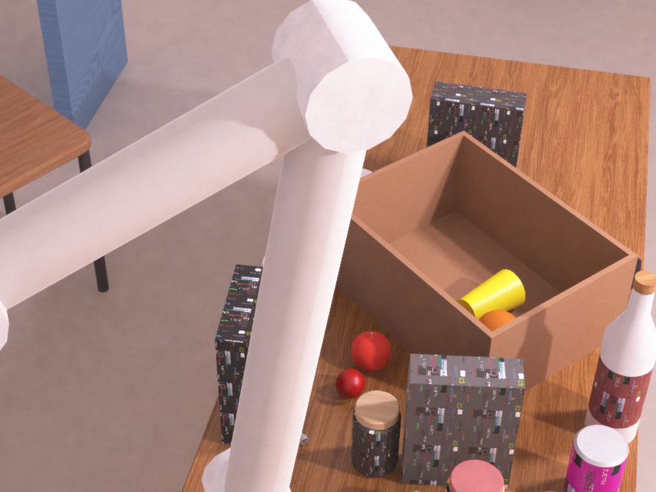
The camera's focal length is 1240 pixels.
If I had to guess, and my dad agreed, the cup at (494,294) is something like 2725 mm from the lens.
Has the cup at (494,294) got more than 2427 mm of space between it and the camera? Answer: nope
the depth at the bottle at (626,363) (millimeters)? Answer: about 1714 mm
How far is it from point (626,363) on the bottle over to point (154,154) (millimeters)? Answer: about 828 mm
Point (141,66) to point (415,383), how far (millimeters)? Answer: about 2431 mm
